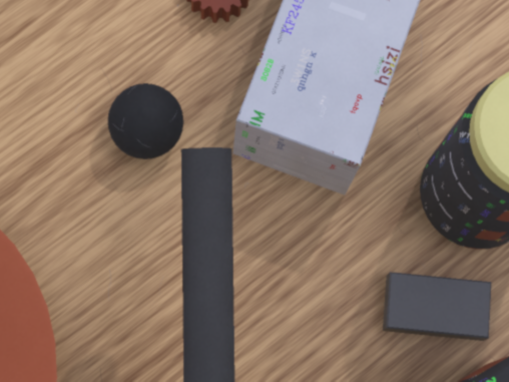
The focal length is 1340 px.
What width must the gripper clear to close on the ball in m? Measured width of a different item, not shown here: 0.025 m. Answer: 0.039
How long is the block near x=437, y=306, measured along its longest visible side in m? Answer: 0.054
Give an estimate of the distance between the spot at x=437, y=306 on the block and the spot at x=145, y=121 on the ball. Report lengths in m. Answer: 0.176
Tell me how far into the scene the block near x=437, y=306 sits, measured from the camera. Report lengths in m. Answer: 0.682
